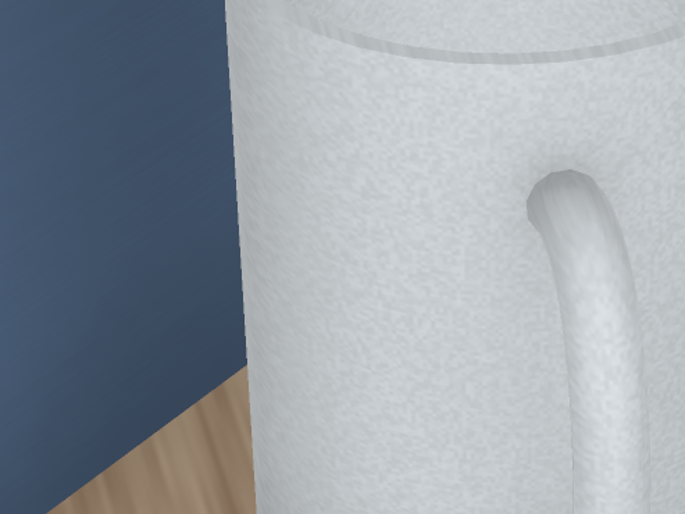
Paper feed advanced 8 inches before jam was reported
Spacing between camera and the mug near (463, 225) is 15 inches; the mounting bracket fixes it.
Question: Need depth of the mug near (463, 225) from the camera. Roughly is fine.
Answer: 15 inches

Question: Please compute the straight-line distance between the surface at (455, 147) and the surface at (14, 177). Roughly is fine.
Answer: 4 inches

